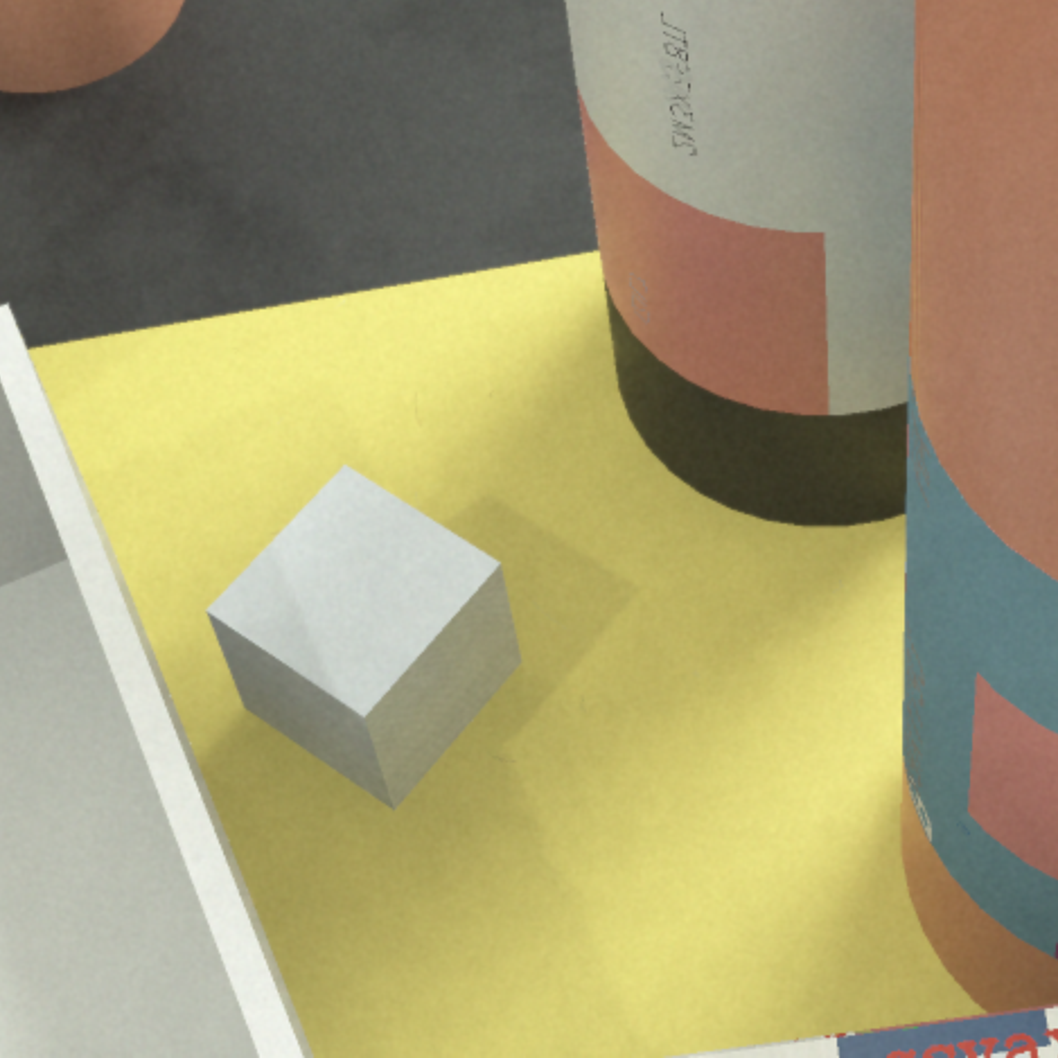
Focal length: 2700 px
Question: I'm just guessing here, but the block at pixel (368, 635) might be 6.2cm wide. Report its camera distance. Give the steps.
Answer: Real size ≈ 4.9 cm
Edges: (269, 547), (469, 718)
Apparent size = √((469 - 269)² + (718 - 547)²) = 263 px
Distance from the camera = focal length · real size / apparent size = 2700 · 4.9 / 263 = 50.3 cm
